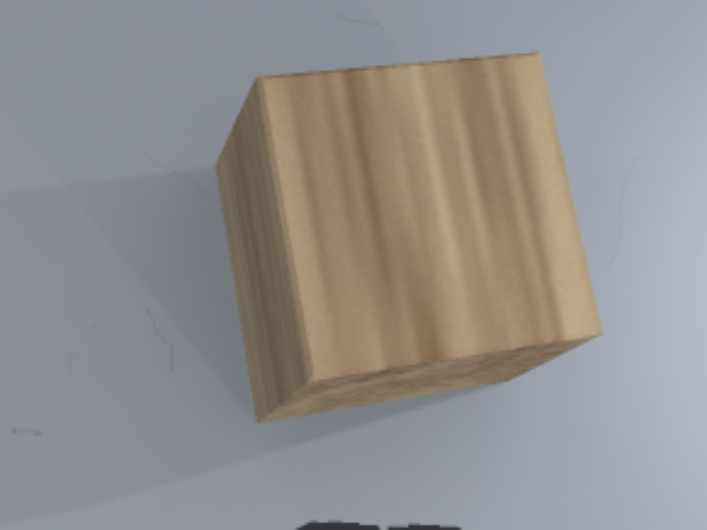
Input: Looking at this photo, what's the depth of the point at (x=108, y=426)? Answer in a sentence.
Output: It's about 27.5 cm away.
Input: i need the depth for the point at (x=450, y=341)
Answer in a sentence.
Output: It's about 23.9 cm away.
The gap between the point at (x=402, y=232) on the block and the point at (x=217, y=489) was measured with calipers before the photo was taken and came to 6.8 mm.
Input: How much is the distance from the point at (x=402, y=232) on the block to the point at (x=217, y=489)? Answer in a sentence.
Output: Roughly 6.8 cm. The 6.8 mm figure must have the wrong number or unit.
